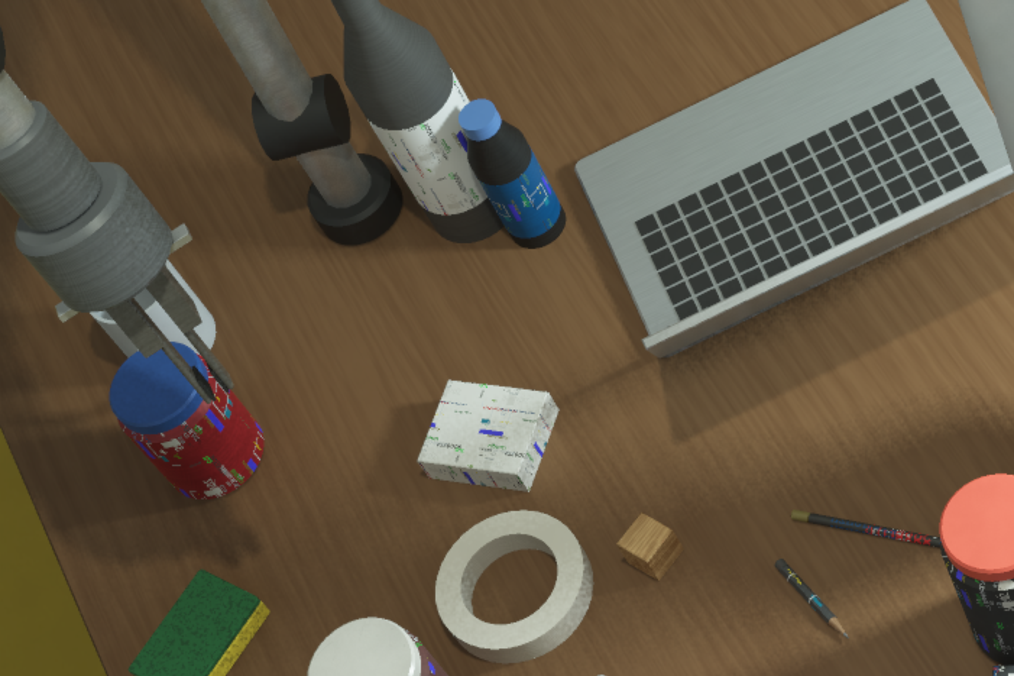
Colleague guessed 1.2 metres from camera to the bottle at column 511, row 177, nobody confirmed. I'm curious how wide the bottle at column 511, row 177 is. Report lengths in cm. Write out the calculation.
Distance from the camera ≈ 195.3 cm
Endpoints: (482, 188), (535, 158)
Span in pixels = √((535 − 482)² + (188 − 158)²) = 61 px
Focal length ≈ 2500 px
Real span = distance from the camera × span in pixels ÷ focal length = 195.3 × 61 ÷ 2500 = 4.8 cm
